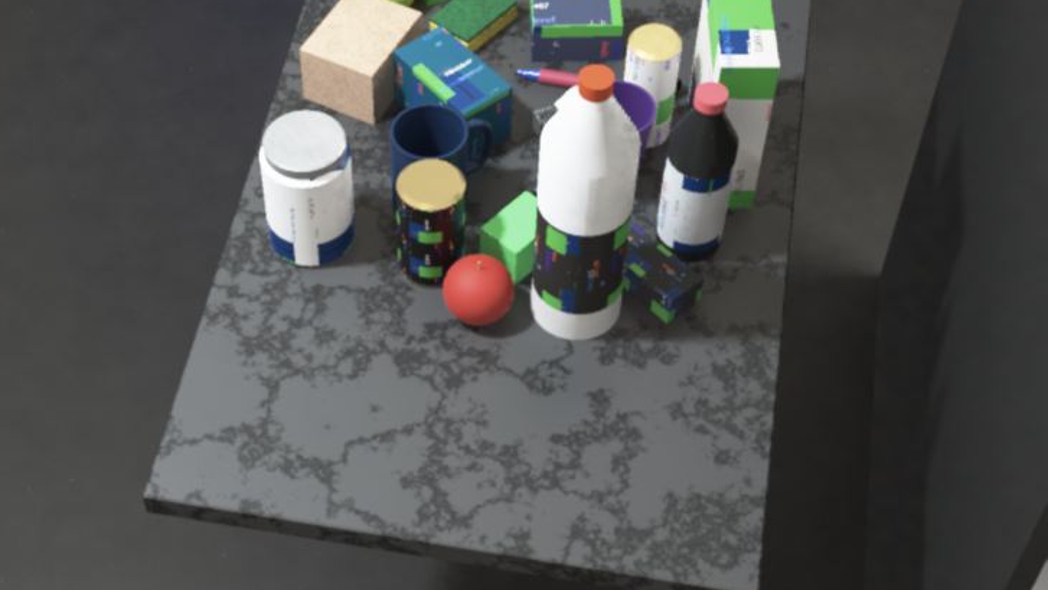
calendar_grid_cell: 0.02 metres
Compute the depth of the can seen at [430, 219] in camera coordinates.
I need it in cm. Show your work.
Real size ≈ 6.4 cm
Edge pixels: (398, 222), (464, 222)
Size in pixels = 464 - 398 = 66 px
Focal length ≈ 1830 px
Distance from the camera = focal length · real size / size in pixels = 1830 · 6.4 / 66 = 177.5 cm
